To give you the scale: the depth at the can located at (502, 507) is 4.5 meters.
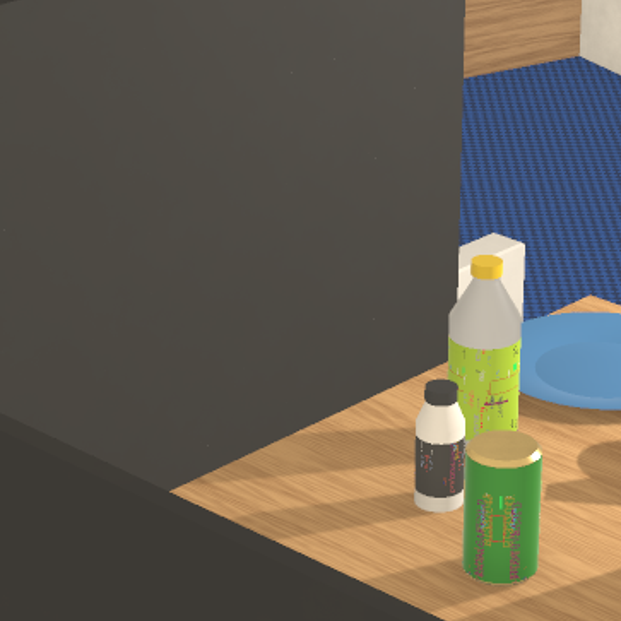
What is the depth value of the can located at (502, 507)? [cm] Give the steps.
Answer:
Depth ≈ 450.0 cm, as given
No estimate is needed, so the answer is 450.0 cm.
